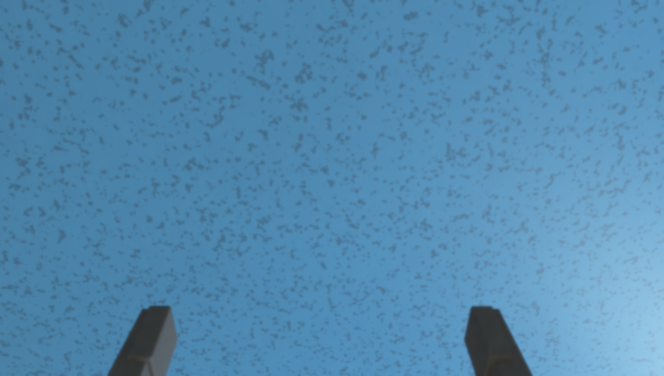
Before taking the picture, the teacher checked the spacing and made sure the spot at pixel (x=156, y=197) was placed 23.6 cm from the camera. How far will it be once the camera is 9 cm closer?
14.6 cm
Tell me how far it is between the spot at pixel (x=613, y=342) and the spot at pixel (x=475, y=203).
14.1 cm
